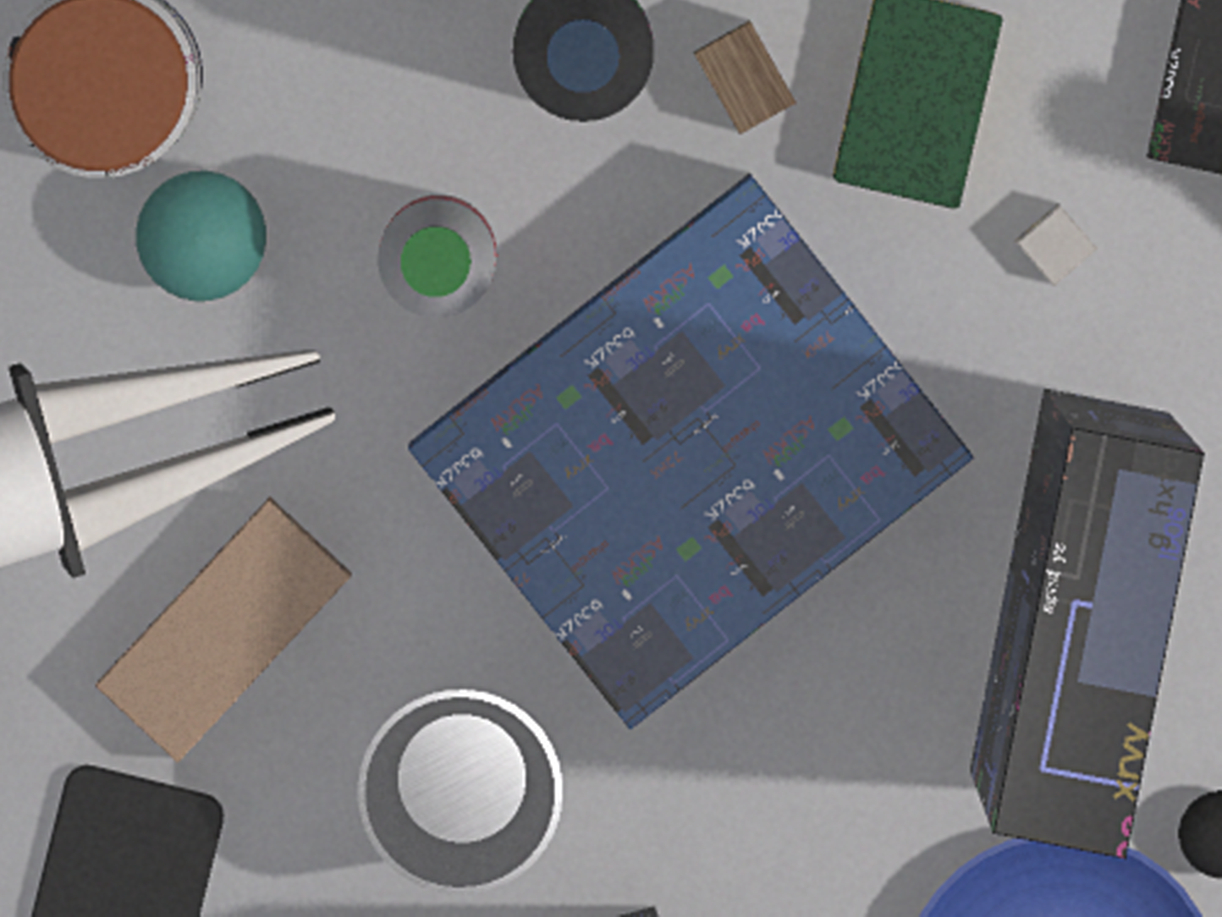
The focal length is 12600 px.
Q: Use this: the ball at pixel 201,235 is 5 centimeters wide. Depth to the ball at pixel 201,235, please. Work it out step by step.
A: True size ~ 5.0 cm (from the question)
Edges: (138, 235), (265, 235)
Apparent size = 265 - 138 = 127 px
Depth = focal length * true size / apparent size = 12600 * 5.0 / 127 = 496.1 cm
